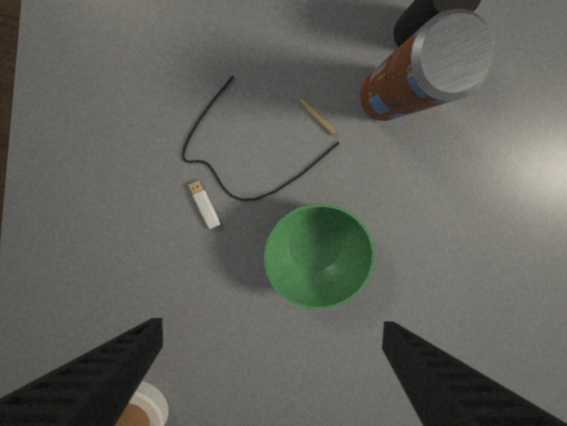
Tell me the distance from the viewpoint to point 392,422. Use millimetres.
394 millimeters
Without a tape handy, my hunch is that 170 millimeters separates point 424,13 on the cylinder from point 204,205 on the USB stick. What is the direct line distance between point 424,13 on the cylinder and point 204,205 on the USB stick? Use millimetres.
268 millimeters
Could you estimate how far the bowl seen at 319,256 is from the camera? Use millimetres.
343 millimeters
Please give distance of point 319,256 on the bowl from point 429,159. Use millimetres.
162 millimeters
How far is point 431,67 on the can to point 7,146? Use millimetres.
1443 millimeters
